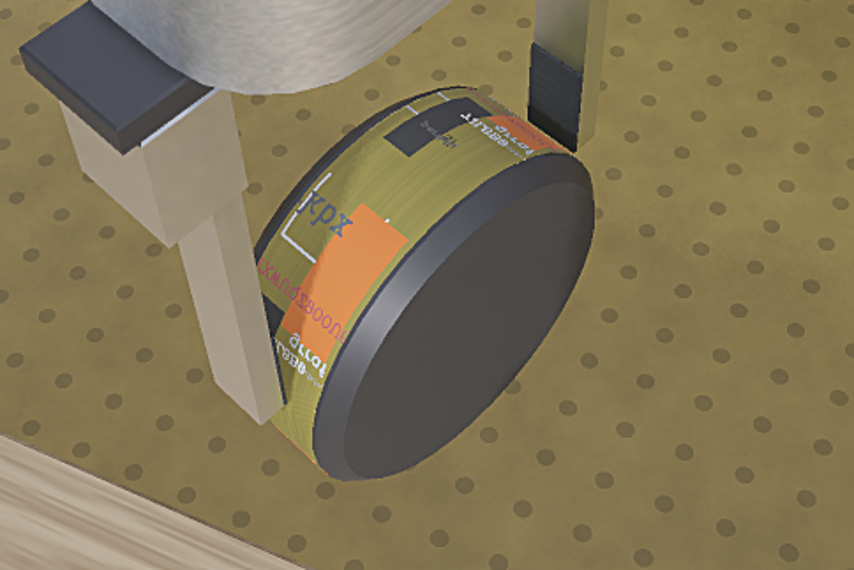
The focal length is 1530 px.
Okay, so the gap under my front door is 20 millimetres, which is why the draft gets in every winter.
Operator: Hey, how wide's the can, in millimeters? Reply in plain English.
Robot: Measured across, the can comes to 81 millimetres.
